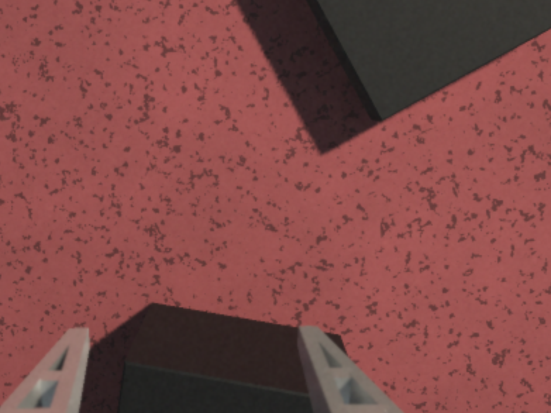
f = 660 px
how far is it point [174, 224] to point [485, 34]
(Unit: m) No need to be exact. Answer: 0.14m
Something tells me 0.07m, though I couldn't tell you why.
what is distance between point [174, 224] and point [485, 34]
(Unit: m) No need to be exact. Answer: 0.14m
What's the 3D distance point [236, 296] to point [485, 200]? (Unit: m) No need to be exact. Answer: 0.11m
